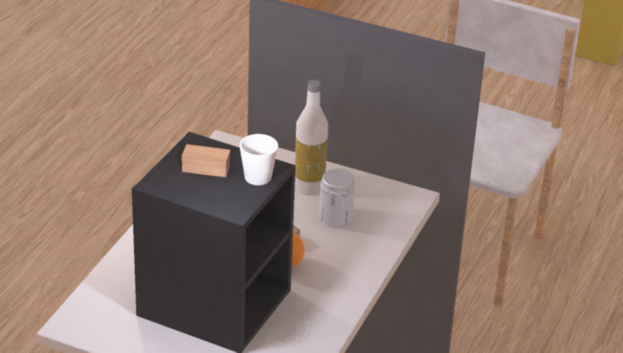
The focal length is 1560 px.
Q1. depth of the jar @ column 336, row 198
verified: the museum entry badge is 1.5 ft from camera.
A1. 12 ft

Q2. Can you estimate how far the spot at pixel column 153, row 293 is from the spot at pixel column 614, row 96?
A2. 10.1 ft

